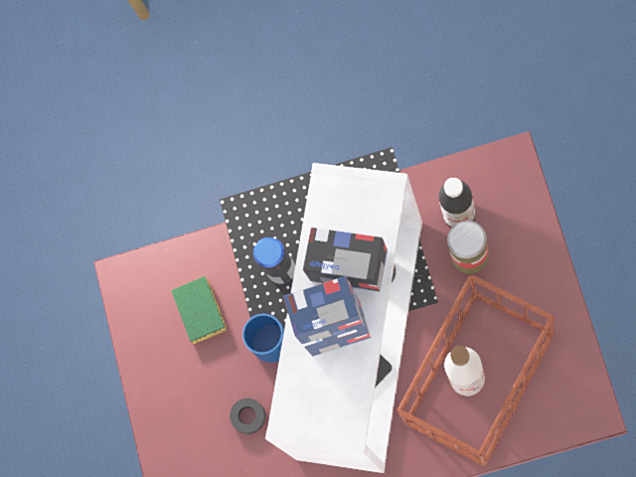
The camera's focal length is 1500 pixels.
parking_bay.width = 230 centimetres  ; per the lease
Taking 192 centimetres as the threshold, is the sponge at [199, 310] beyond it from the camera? Yes
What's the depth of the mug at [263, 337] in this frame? 266 centimetres or so.
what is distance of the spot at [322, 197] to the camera Roughly 240 centimetres from the viewpoint.
